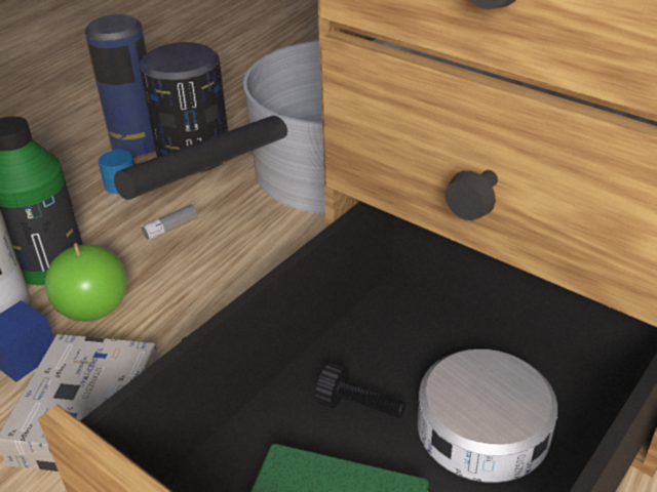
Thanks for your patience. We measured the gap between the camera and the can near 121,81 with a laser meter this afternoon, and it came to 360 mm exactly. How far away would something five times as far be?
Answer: That comes to 1800 mm.
